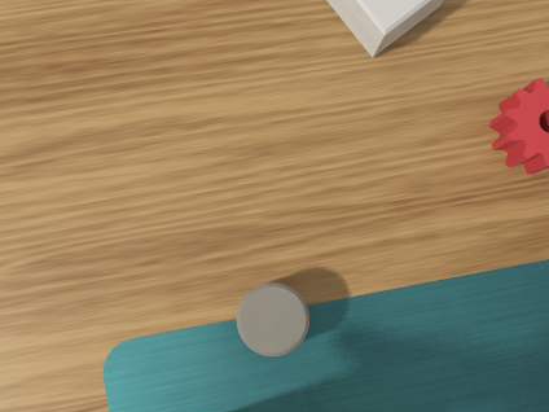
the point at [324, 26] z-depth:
10.6 in
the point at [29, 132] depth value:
10.2 in
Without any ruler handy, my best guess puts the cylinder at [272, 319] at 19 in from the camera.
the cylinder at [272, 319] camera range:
8.9 in
